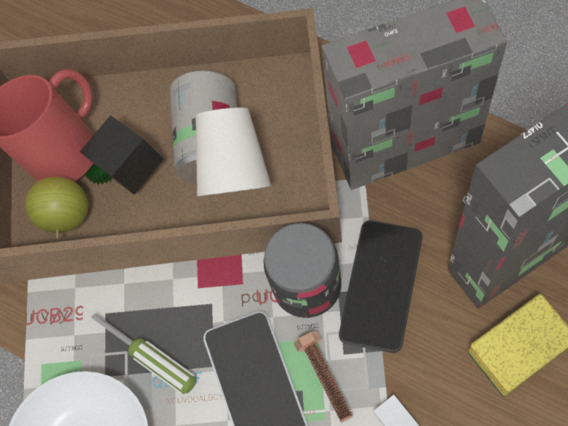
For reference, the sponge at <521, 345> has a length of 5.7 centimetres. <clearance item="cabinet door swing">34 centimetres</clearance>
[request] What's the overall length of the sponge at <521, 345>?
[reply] 5.7 centimetres
